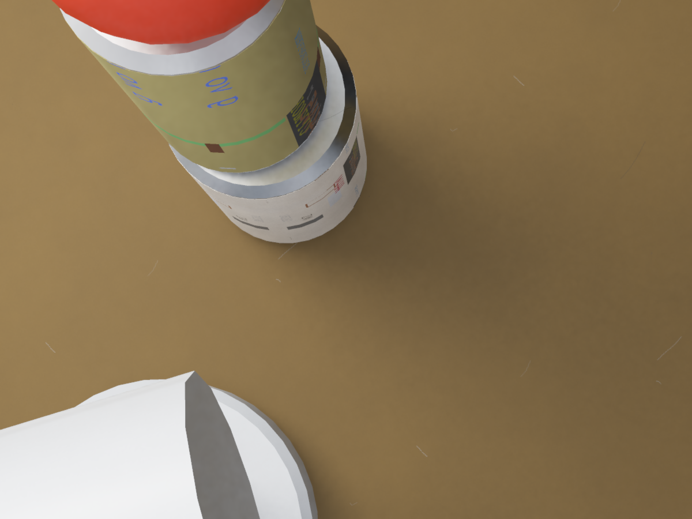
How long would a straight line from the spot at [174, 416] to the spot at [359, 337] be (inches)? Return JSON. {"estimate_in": 7.6}
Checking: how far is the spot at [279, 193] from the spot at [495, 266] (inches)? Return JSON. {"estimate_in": 5.4}
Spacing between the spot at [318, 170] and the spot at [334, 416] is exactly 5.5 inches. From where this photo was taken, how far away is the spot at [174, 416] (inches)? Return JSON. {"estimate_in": 12.5}
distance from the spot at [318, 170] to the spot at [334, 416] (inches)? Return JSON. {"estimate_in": 5.5}
